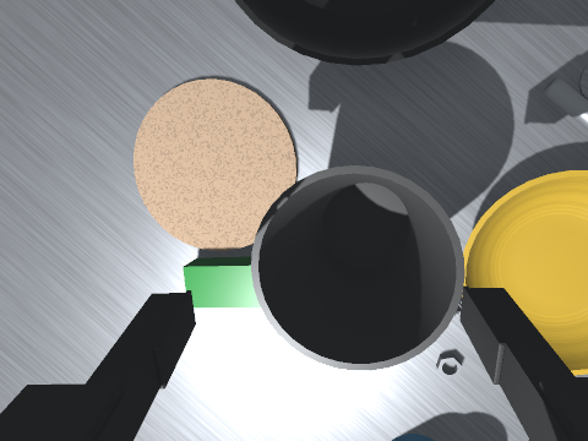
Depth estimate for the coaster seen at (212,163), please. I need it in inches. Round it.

10 inches

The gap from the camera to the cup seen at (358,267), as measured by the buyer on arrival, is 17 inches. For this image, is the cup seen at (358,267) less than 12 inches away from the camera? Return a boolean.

false

